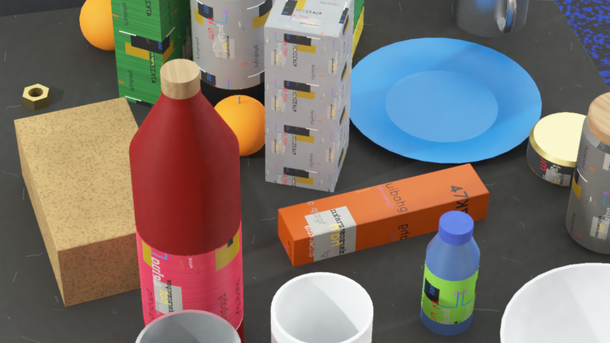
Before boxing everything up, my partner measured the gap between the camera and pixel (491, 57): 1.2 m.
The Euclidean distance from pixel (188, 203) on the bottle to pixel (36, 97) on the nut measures 0.344 m.
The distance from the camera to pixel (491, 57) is 1.2 m.
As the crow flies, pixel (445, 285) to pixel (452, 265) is 0.017 m.
